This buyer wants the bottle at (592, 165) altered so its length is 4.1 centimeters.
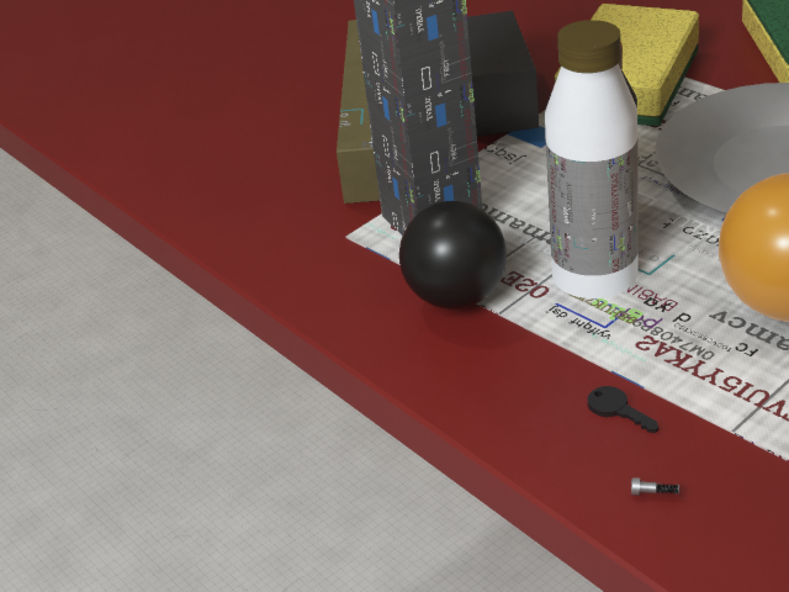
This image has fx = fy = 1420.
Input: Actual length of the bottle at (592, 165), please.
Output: 14.7 centimeters.
